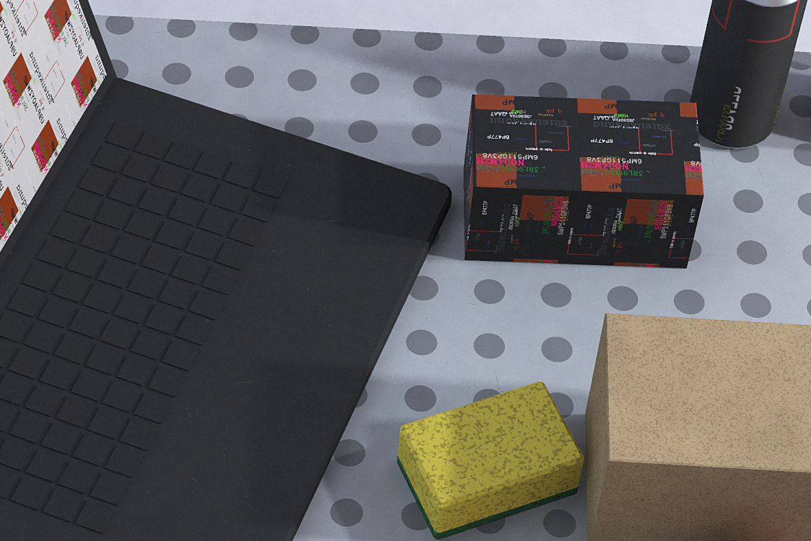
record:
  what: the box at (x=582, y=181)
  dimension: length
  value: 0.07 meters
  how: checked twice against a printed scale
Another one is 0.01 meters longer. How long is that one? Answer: 0.08 meters
